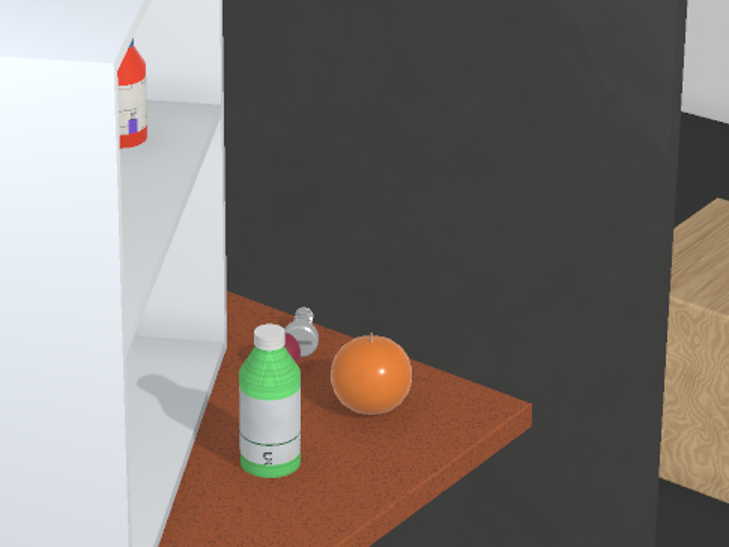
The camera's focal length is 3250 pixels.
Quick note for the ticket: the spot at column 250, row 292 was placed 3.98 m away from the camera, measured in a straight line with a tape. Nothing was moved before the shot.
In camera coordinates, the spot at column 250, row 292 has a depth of 3.98 m.
